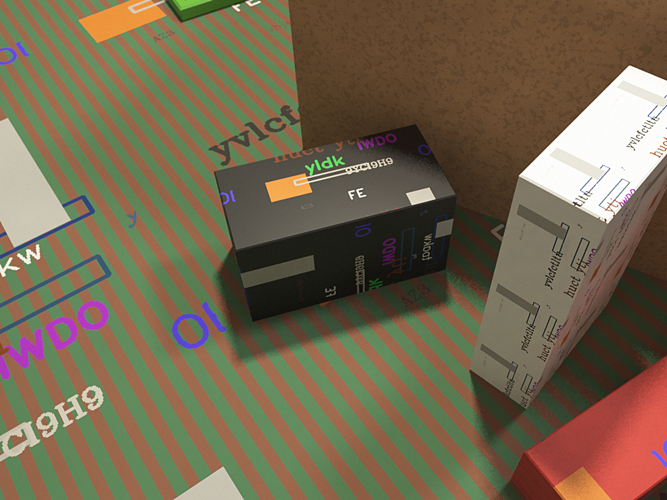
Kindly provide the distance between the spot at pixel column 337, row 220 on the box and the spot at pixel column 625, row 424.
7 inches.

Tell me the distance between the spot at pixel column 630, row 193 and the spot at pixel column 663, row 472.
6 inches.

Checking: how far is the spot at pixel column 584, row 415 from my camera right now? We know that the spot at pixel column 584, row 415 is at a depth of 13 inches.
13 inches.

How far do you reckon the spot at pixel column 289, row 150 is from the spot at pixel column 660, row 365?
12 inches.

